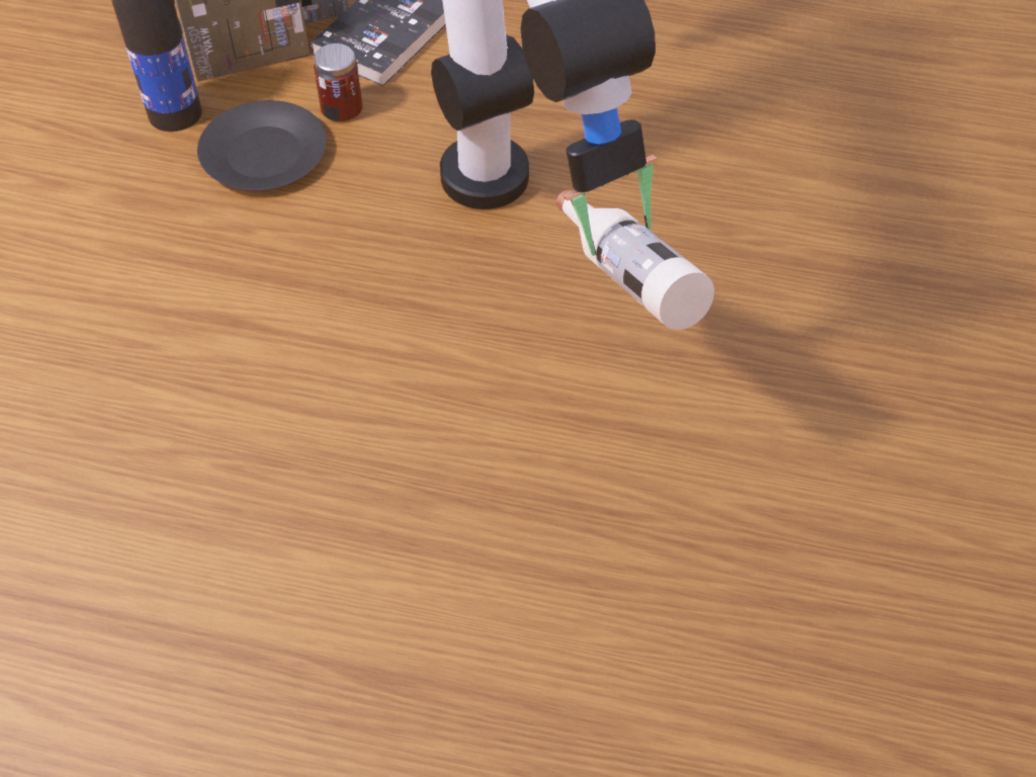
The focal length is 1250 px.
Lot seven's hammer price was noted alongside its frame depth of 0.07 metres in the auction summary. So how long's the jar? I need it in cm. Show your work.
Depth ≈ 200.8 cm
Edges: (332, 43), (342, 121)
Size in the image = √((342 - 332)² + (121 - 43)²) = 79 px
Physical size = depth · size in the image / focal length = 200.8 · 79 / 1250 = 12.7 cm
